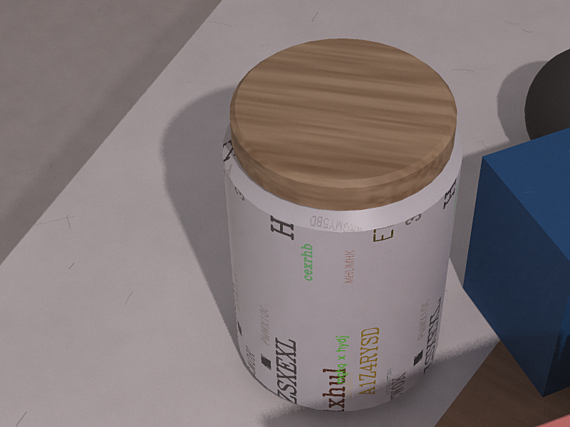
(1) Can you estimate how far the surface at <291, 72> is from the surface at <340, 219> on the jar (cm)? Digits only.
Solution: 6.5
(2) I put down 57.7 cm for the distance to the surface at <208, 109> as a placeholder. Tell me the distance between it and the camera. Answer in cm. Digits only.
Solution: 61.1
